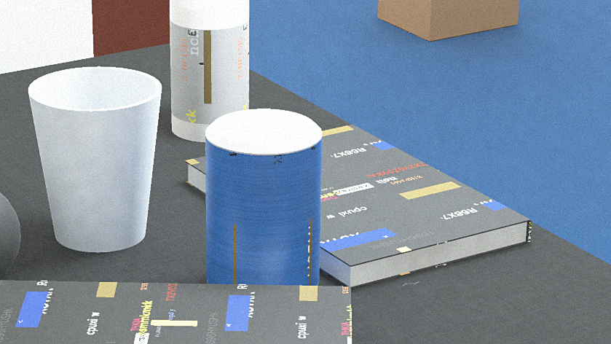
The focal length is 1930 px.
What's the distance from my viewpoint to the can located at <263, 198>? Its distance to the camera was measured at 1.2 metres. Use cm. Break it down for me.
Depth ≈ 120.0 cm (as stated)
So the depth is 120.0 cm.
